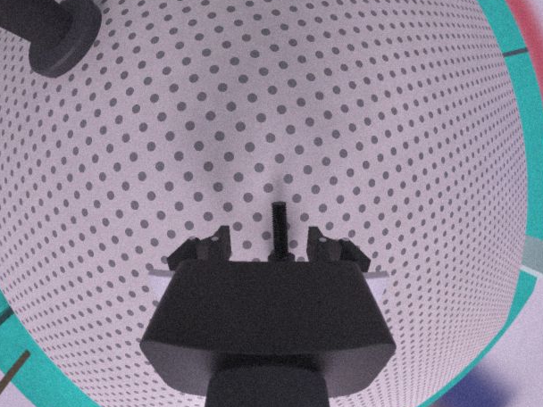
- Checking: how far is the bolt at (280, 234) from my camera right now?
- 17 cm.
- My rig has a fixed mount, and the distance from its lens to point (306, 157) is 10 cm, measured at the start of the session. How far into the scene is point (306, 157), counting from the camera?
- 10 cm.
